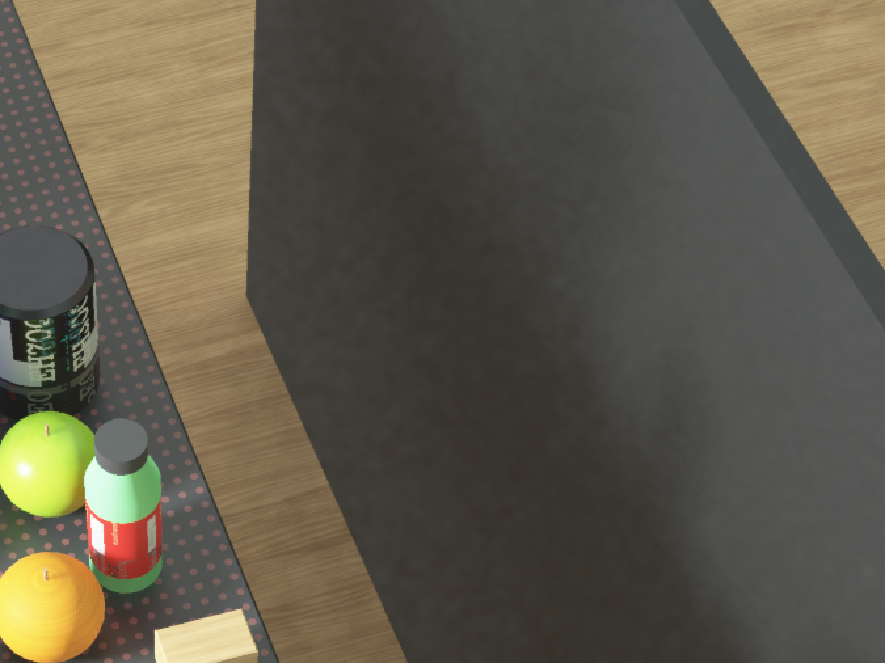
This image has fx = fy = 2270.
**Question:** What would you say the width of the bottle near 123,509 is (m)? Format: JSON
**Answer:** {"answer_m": 0.04}

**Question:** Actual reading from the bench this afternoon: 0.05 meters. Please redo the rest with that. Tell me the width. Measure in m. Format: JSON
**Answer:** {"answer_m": 0.05}

